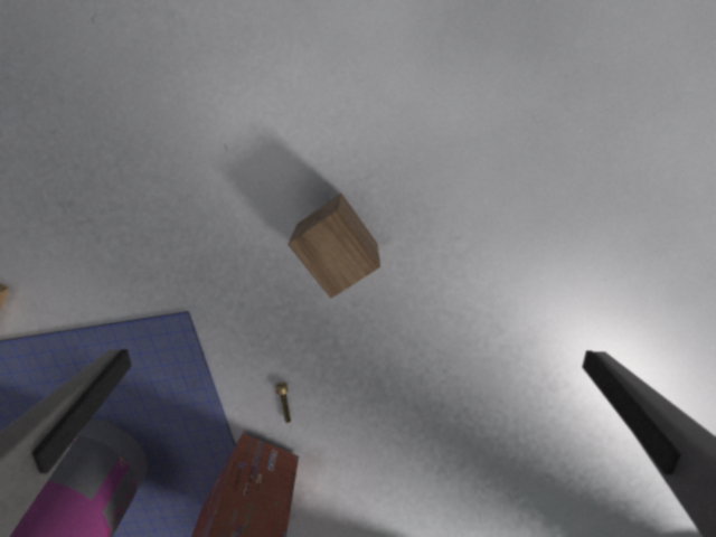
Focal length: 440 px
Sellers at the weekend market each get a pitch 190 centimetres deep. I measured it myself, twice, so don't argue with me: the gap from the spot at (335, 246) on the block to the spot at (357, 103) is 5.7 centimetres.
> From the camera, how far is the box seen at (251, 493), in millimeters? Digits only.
201
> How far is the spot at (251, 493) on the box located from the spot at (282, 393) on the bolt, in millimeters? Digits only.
46
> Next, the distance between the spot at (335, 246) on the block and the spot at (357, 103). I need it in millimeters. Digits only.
57
